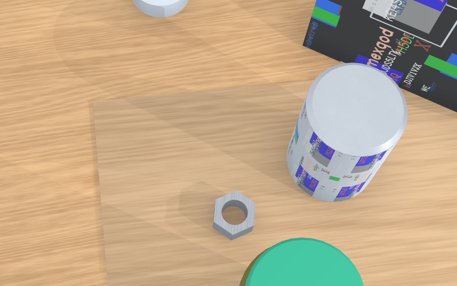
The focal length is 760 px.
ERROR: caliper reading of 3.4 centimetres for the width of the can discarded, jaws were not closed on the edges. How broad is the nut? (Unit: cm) Something like 3.2 centimetres.
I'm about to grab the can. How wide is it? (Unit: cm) Roughly 7.2 centimetres.
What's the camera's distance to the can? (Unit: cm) Approximately 53.7 centimetres.
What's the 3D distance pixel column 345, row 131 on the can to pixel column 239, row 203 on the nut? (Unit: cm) They're about 12.2 centimetres apart.
